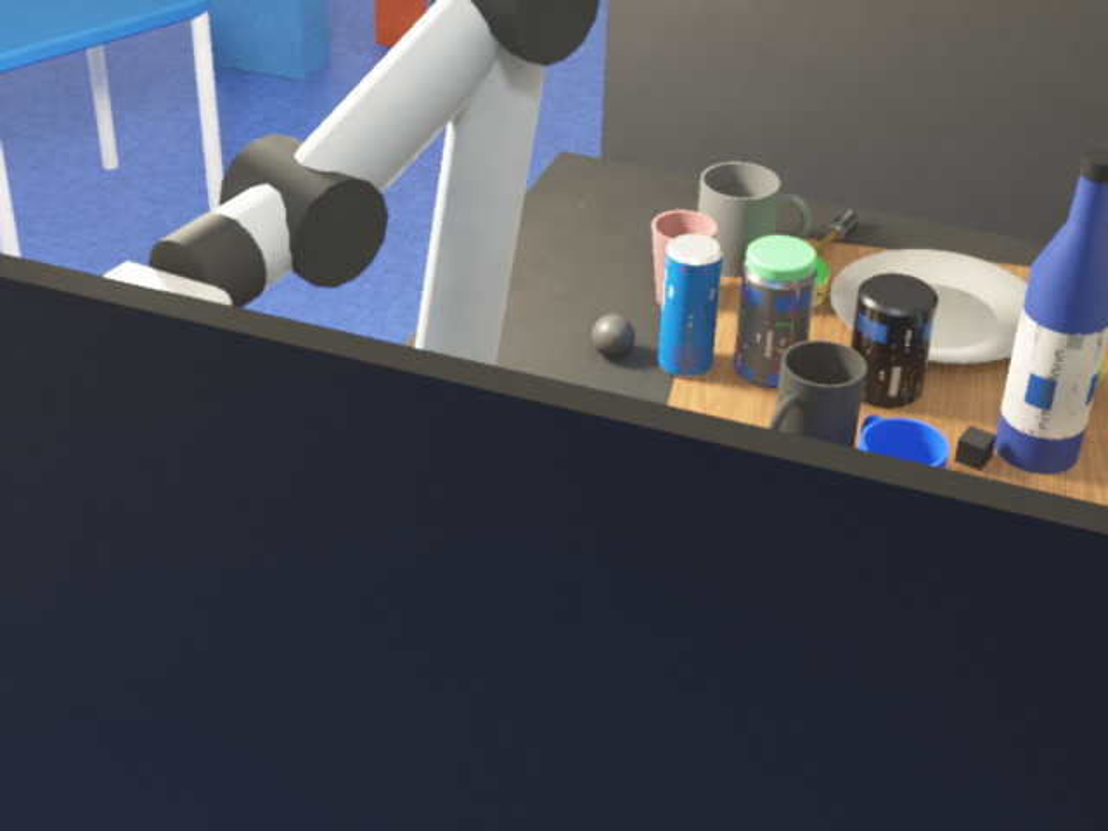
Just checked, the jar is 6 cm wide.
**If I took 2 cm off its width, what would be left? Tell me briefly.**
Going by the figure you gave, it's 4 cm.

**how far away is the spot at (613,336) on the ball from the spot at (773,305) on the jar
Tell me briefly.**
It comes to 15 cm.

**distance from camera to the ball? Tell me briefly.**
156 cm from the camera.

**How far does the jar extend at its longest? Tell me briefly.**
It's 13 cm long.

